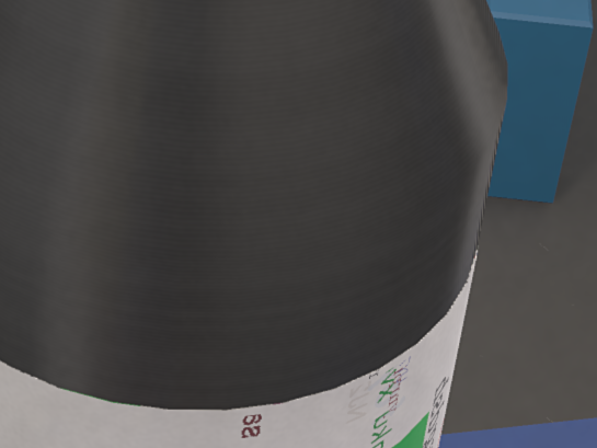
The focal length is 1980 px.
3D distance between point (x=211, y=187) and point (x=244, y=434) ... 3.3 centimetres
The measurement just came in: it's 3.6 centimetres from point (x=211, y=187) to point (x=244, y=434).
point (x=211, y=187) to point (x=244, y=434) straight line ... 3.6 centimetres
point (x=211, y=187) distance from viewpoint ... 21 centimetres
